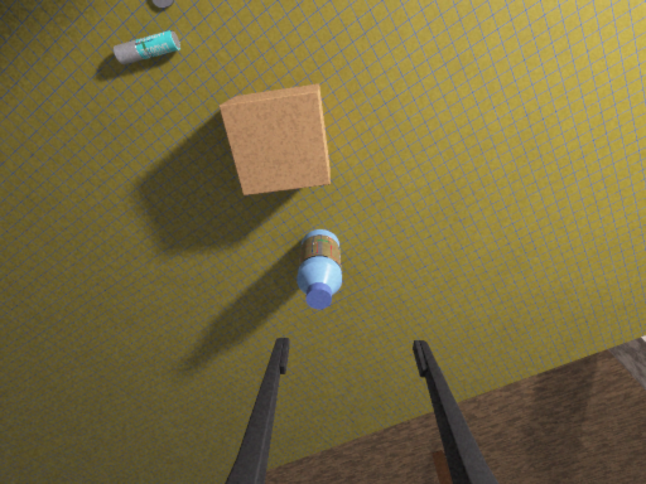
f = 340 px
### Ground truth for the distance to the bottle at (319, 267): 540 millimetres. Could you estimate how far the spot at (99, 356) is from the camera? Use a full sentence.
The camera sees the spot at (99, 356) at a depth of 822 millimetres.

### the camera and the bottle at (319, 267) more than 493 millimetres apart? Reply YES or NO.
YES

